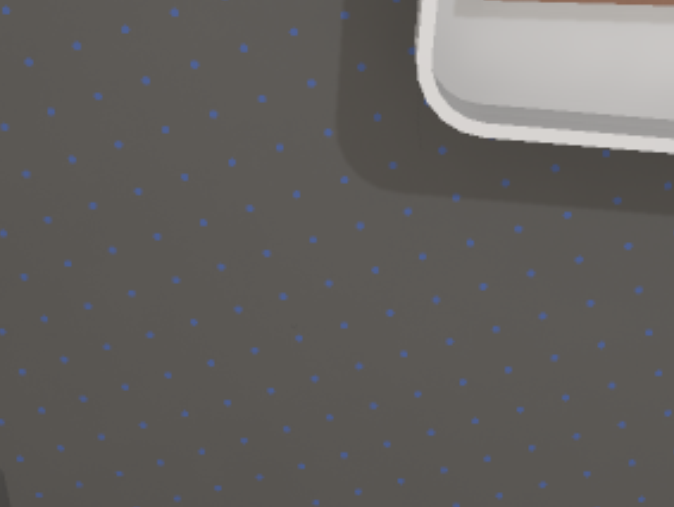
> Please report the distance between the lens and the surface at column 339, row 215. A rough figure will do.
0.18 metres.
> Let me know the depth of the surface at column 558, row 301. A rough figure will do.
0.18 metres.
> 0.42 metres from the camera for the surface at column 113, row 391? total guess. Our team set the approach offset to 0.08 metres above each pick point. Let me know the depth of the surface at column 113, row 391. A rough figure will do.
0.2 metres.
